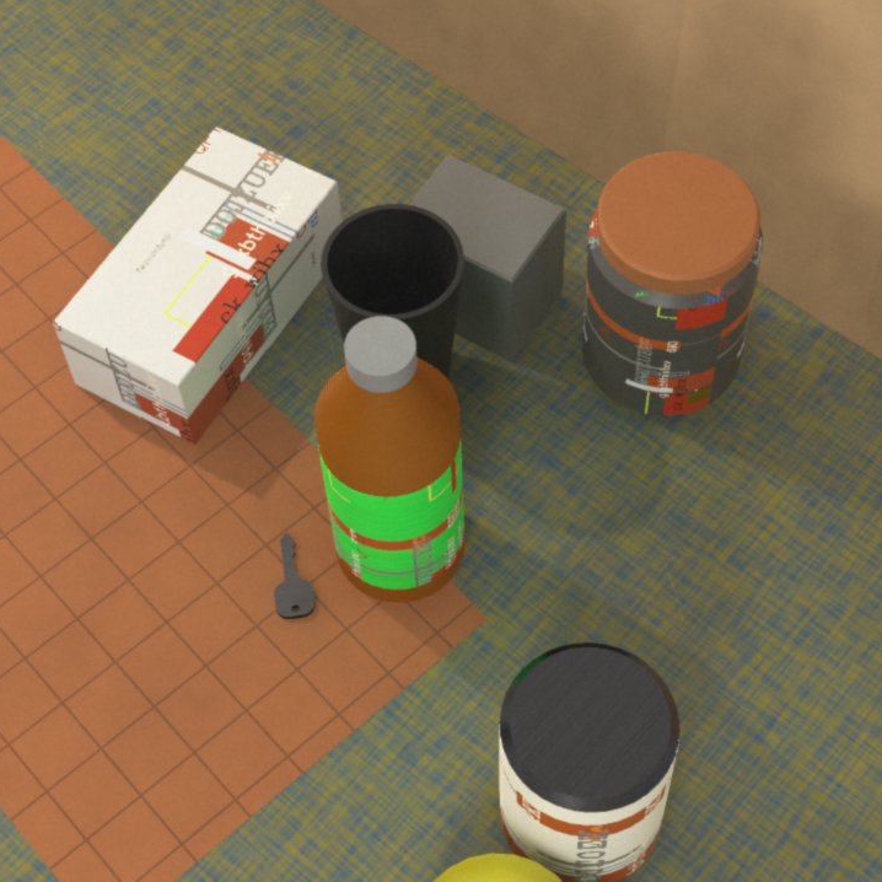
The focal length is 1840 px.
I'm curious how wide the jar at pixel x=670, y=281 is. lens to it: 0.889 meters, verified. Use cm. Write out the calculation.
Distance from the camera = 88.9 cm, as given
Edges: (586, 278), (753, 289)
Apparent size = √((753 − 586)² + (289 − 278)²) = 167 px
Physical size = distance from the camera × apparent size / focal length = 88.9 × 167 / 1840 = 8.1 cm
